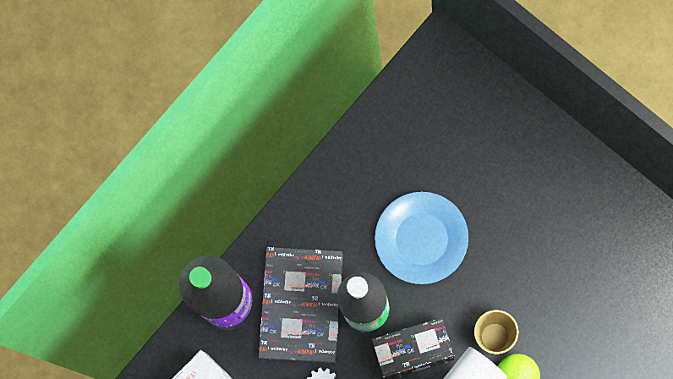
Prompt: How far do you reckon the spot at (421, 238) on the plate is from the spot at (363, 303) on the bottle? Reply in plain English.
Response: The distance is about 0.28 metres.

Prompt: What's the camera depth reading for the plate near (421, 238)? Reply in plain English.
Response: About 2.6 metres from the camera.

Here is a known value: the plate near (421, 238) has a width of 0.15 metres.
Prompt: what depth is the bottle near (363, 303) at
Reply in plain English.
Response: That's 2.31 metres.

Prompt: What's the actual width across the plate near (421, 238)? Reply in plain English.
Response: According to the information above, 0.15 metres.

